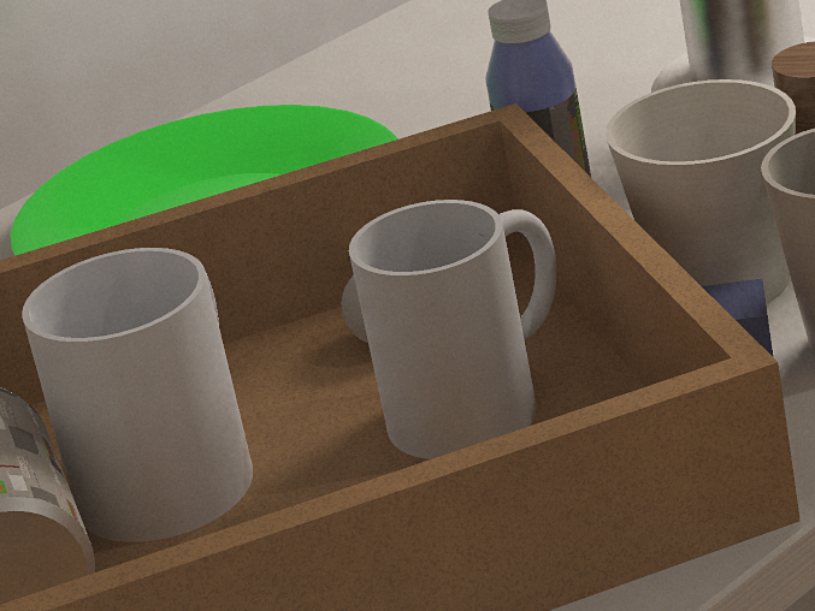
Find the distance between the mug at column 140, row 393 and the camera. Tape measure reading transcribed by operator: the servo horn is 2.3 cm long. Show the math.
Real span ≈ 12.7 cm
Opposite edges: (103, 254), (181, 533)
Span in pixels = √((181 - 103)² + (533 - 254)²) = 290 px
Focal length ≈ 2500 px
Depth = focal length · real span / span in pixels = 2500 · 12.7 / 290 = 109.5 cm
